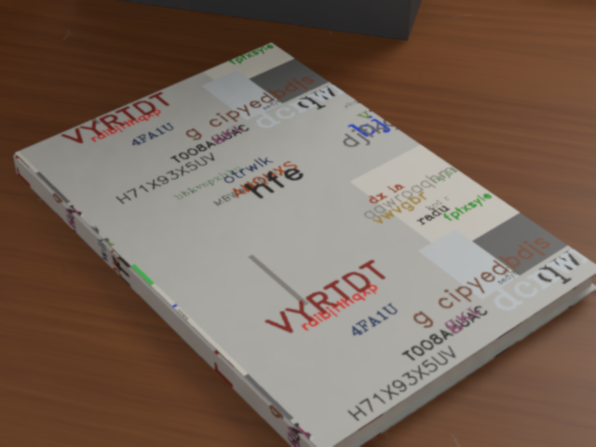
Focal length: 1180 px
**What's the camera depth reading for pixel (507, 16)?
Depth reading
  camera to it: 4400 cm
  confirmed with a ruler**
About 60.4 cm, going by the photo. Is 4400 cm a typo?

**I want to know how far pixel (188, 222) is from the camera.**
46.5 cm.

